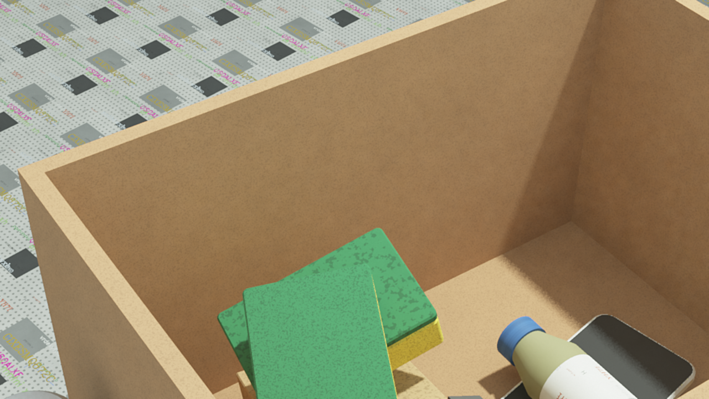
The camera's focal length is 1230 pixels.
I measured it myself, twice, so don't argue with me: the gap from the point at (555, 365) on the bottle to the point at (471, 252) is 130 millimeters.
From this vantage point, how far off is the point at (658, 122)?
Roughly 717 millimeters.
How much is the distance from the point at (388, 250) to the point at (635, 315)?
Roughly 228 millimeters.
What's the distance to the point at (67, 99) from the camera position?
Roughly 1963 millimeters.
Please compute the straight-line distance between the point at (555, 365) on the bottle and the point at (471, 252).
130 millimeters.
